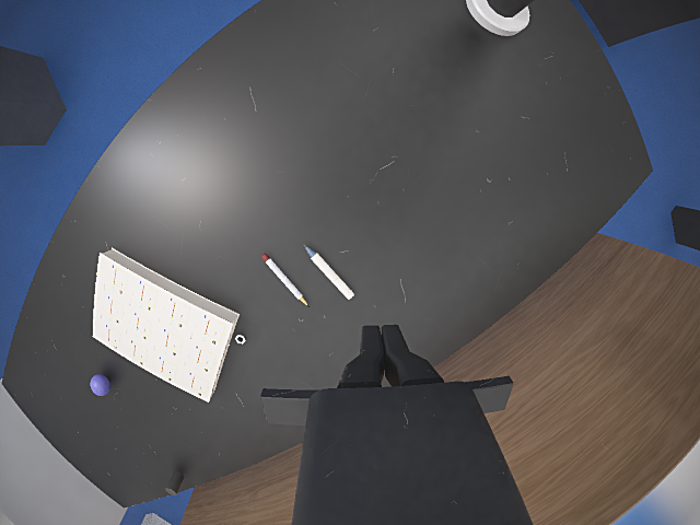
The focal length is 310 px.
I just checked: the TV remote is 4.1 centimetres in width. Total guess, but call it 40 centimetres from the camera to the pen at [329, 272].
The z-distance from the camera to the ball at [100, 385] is 38 centimetres.
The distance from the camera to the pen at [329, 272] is 36 centimetres.
